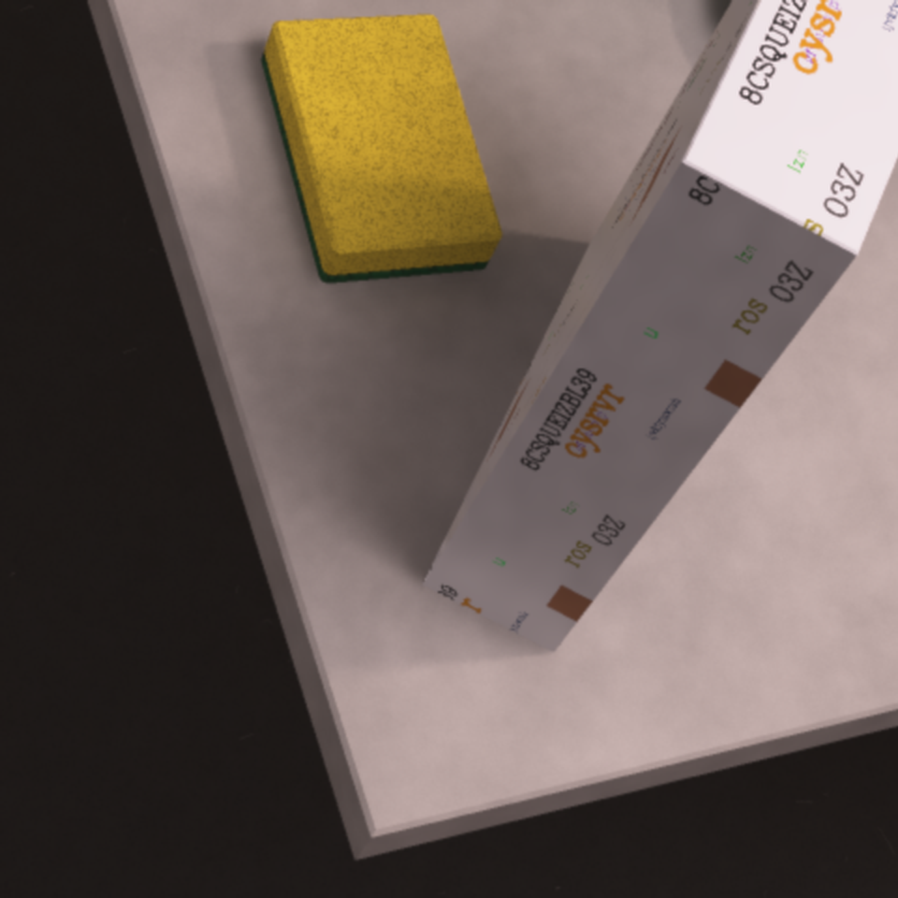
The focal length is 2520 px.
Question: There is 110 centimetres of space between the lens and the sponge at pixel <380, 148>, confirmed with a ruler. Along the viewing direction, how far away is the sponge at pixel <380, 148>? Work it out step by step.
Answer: Distance = 110.0 cm (given)
No estimate is needed, so the answer is 110.0 cm.
